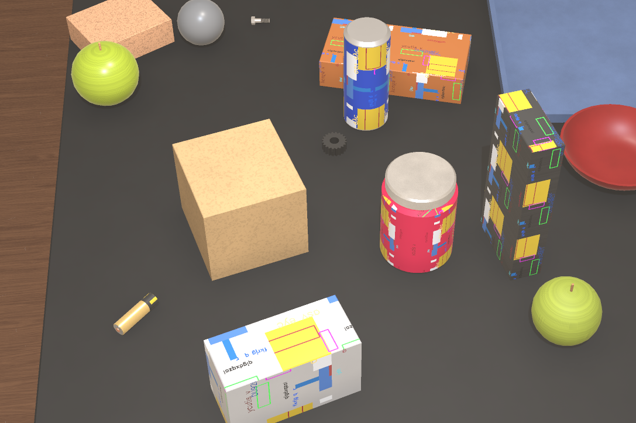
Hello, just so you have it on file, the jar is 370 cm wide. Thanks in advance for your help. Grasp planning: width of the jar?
It looks closer to 7.5 cm, so I'd double-check that 370 cm.
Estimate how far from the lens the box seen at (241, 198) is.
111.6 cm
